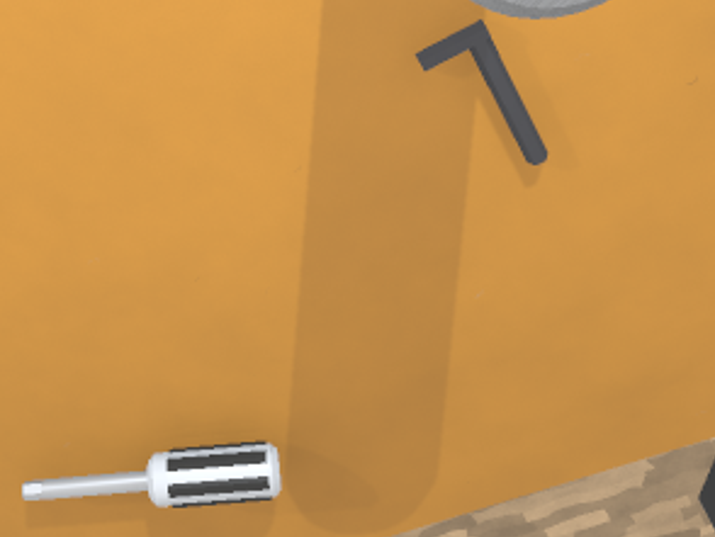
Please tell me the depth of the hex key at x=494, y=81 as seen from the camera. Approximately 13.3 inches.
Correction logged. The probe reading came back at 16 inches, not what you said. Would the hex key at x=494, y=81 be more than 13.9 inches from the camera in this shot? Yes.
